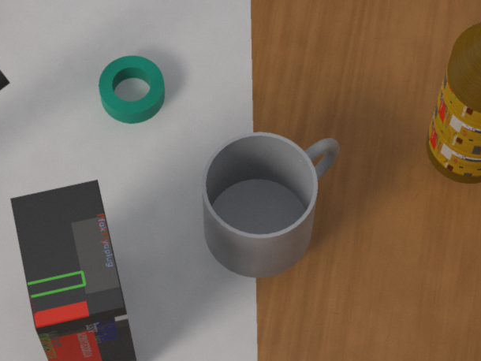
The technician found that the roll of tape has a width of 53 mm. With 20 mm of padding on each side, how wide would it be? 93 mm
